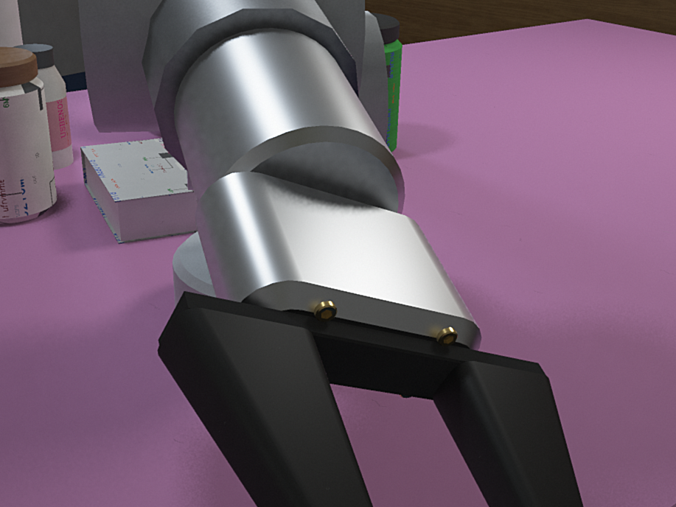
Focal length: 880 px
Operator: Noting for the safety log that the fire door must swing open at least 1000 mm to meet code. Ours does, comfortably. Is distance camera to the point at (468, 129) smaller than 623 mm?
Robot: No.
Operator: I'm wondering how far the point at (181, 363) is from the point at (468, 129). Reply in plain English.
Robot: Between the point at (468, 129) and the point at (181, 363), the distance is 692 mm.
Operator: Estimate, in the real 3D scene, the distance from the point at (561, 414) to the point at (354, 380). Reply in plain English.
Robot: Measured in 3D, the distance from the point at (561, 414) to the point at (354, 380) is 238 mm.
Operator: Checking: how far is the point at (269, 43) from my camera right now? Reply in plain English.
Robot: Measured from the camera, the point at (269, 43) is 257 mm away.
